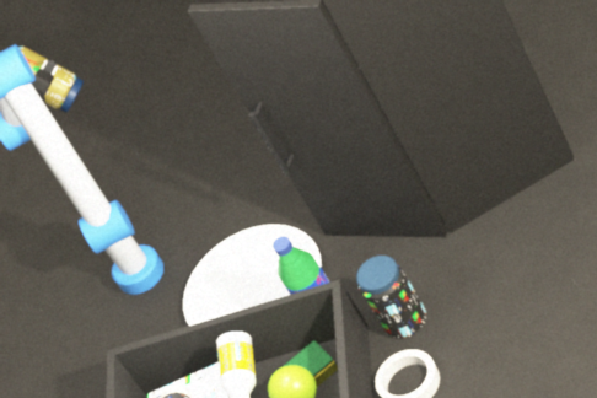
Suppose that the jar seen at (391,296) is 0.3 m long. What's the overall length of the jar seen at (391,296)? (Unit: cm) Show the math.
Physical span = 30.0 cm, as given
There's nothing to calculate: the length is 30.0 cm.
